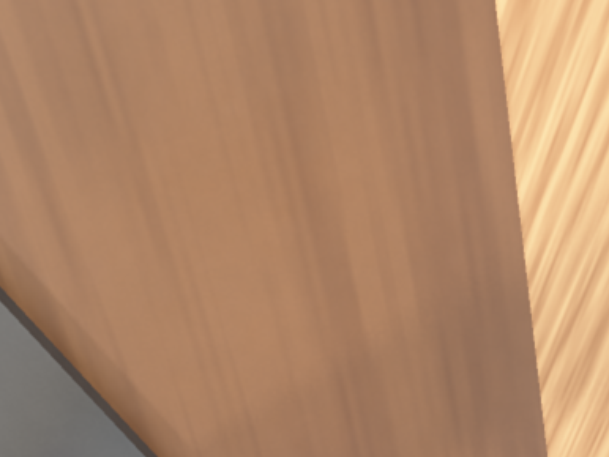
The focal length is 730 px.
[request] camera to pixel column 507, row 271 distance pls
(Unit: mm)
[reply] 111
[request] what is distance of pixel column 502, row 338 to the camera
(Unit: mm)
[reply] 114
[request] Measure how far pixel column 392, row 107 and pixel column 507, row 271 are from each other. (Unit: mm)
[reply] 30
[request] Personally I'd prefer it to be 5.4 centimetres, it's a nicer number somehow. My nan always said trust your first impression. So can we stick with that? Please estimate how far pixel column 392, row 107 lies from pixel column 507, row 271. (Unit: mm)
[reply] 30
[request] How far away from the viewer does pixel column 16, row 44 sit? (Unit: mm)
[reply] 95
